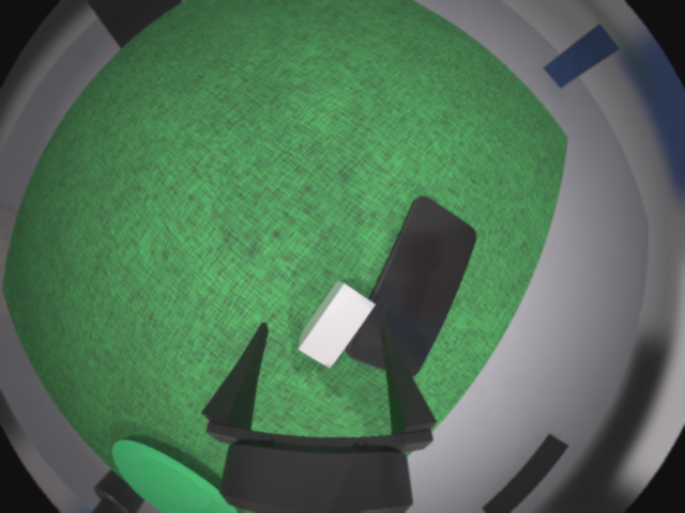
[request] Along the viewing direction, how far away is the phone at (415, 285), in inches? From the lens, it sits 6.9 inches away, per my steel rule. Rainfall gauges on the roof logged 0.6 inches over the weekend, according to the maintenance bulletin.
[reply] 6.9 inches
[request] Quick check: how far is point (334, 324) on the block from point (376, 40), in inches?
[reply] around 11.9 inches
